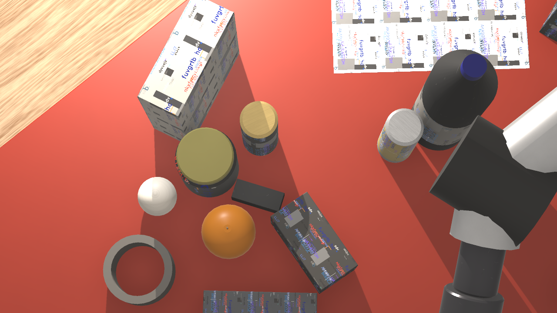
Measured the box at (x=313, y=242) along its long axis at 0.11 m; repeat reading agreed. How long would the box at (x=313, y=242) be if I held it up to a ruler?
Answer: 0.11 m
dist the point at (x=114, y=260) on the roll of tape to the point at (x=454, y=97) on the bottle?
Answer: roughly 0.47 m
